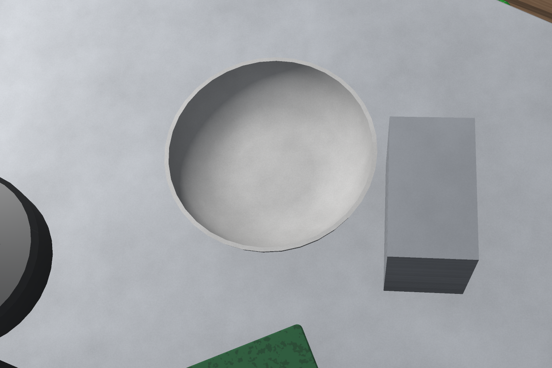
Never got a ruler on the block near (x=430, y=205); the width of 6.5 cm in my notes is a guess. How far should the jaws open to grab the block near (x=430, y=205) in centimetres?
Somewhere near 5.5 cm.
